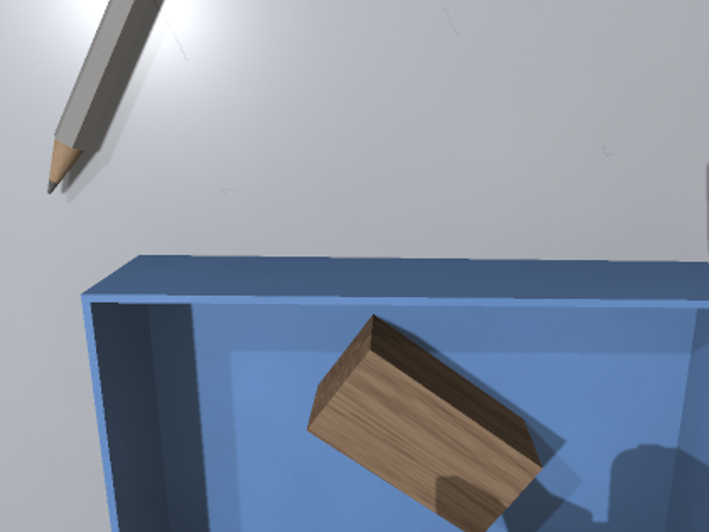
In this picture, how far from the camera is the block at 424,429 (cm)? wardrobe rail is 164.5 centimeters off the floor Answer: 19.2 cm
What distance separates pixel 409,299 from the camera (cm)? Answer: 17.5 cm
